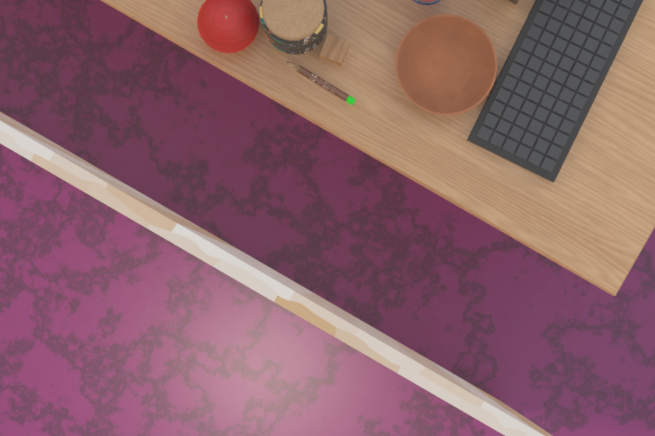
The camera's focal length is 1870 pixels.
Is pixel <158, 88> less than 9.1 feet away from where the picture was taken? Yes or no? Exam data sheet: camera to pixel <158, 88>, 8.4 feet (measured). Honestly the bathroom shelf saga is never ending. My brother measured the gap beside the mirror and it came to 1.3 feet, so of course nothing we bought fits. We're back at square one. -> Yes.
